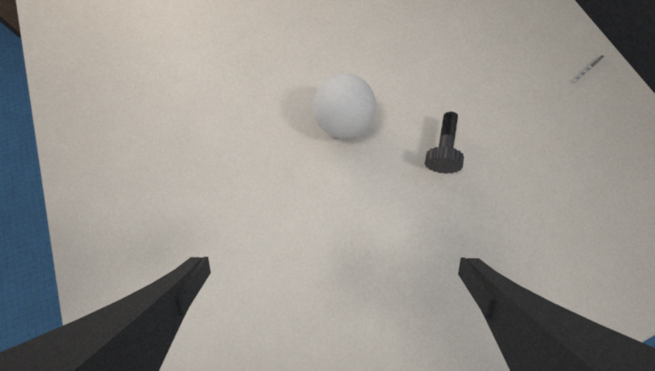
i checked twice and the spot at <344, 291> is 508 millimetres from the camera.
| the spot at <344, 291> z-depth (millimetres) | 508 |
